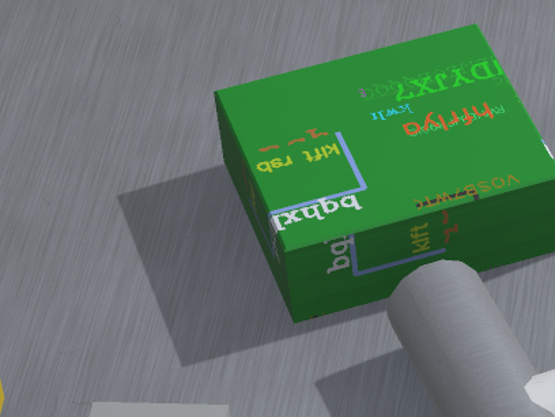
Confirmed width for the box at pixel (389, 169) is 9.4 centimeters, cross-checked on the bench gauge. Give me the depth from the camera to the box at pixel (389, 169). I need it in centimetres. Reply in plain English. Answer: The depth is 90.3 centimeters.
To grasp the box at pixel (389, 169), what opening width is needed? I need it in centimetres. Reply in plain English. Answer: 9.4 centimeters
